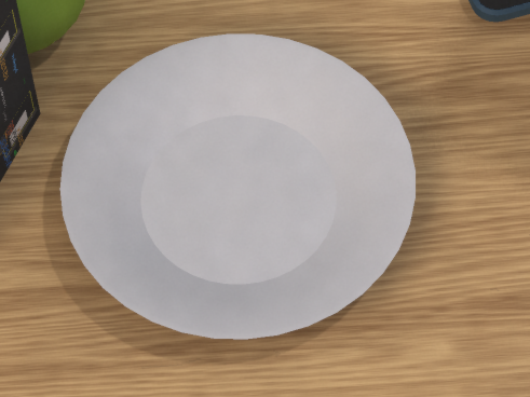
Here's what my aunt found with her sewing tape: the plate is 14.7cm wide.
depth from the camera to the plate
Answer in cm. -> Depth: 82.1cm.
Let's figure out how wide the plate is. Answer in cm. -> Based on your figure, 14.7cm.
